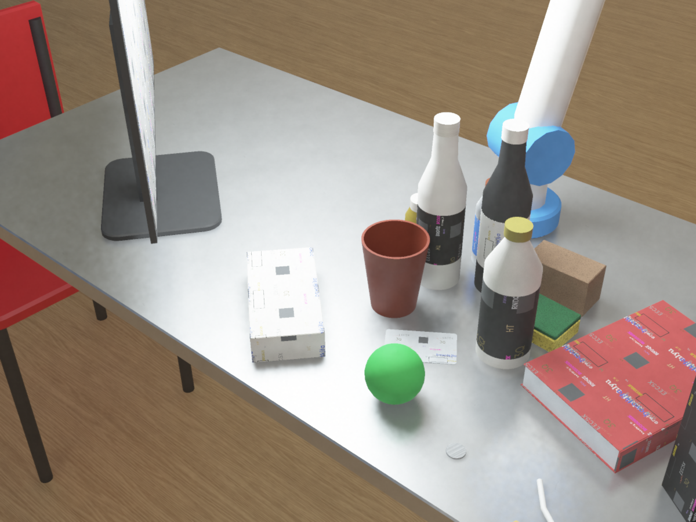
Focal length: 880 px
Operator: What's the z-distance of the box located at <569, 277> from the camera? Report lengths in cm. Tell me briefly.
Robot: Maybe 107.5 centimetres.
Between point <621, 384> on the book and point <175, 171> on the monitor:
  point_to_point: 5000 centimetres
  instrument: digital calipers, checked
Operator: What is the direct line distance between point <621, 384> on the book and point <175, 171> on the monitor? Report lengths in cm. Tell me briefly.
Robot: About 74.7 centimetres, going by the photo. Is 5000 centimetres a typo?
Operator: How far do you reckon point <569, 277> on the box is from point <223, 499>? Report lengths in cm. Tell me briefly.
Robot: I get 106.1 centimetres.
